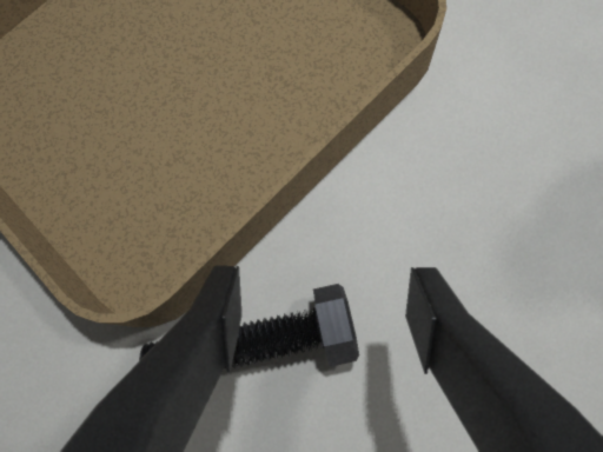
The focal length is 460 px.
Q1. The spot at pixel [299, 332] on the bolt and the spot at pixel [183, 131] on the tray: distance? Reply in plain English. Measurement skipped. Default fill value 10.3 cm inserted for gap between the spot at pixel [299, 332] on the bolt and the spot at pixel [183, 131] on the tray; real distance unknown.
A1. They're about 10.5 cm apart.

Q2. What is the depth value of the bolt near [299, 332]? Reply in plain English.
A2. That's 16.4 cm.

